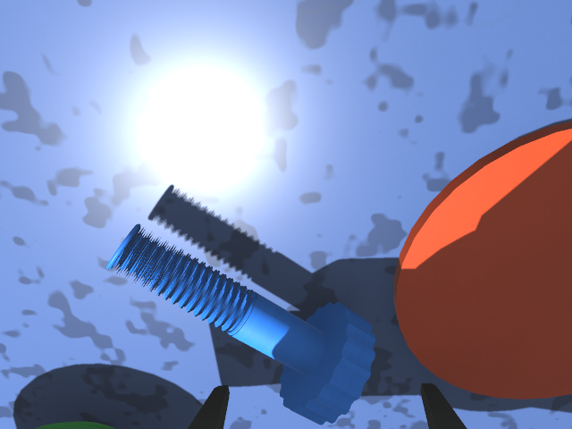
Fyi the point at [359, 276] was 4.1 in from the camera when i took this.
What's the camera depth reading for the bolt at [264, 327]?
3.5 in
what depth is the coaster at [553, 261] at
3.7 in
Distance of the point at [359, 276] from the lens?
4.1 in
